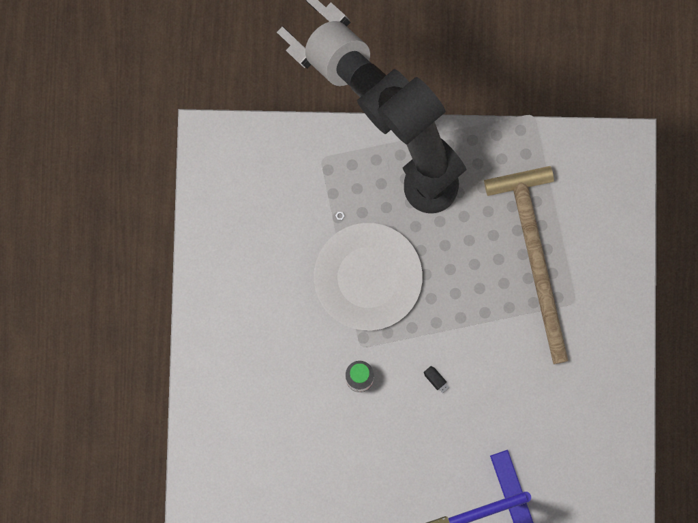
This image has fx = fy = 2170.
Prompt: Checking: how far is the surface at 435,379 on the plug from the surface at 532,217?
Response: 1 foot.

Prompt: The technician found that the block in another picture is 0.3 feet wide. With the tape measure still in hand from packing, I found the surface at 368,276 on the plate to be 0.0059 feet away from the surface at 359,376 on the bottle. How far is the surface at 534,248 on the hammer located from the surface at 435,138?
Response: 1.2 feet.

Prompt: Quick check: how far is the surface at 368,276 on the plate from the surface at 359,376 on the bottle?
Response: That 0.0059 feet doesn't fit this picture. I'd estimate 0.7 feet.

